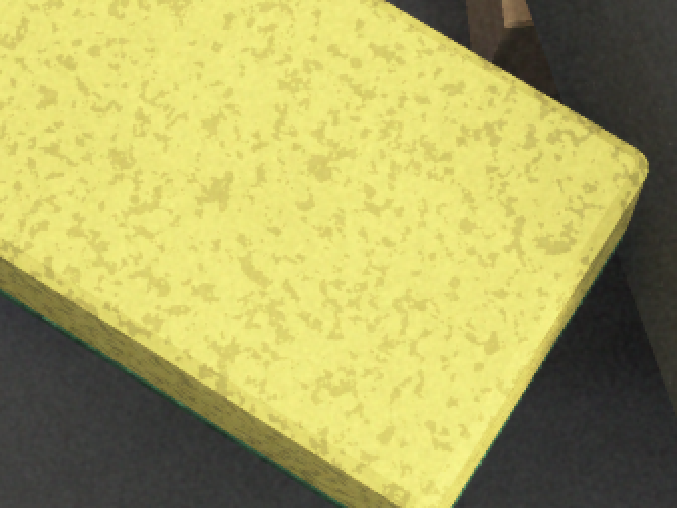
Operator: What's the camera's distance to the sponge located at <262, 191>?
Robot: 380 millimeters
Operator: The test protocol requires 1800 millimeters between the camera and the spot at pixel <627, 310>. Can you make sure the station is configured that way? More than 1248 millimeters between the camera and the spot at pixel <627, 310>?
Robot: No
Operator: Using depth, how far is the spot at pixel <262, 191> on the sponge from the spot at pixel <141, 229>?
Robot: 18 millimeters
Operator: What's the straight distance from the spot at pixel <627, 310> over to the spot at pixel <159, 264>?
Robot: 134 millimeters
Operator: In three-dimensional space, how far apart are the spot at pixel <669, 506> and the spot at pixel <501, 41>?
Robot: 88 millimeters
